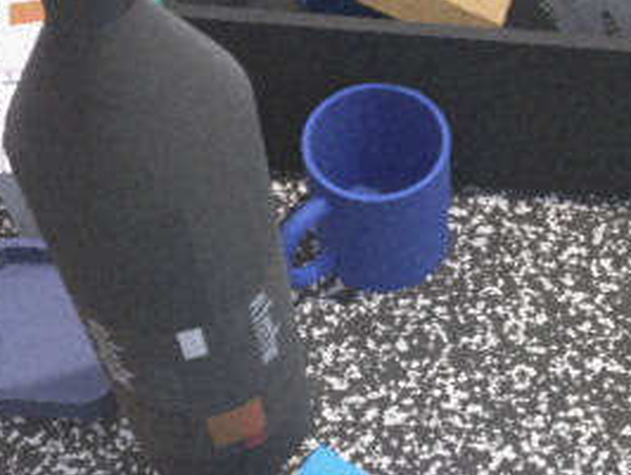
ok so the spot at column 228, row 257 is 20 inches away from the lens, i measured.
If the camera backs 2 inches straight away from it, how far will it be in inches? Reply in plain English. That would be 22 inches.
